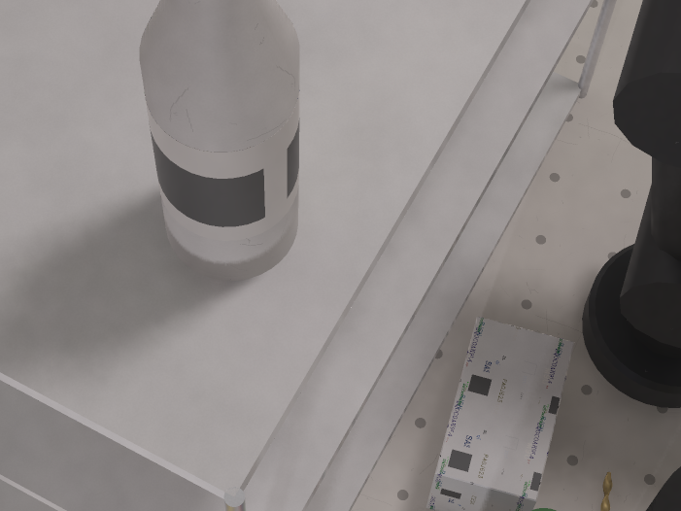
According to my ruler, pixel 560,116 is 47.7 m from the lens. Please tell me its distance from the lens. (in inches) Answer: It looks closer to 47.7 inches, so I'd double-check that 47.7 m.
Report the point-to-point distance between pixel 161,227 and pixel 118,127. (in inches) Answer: The distance is about 2.2 inches.
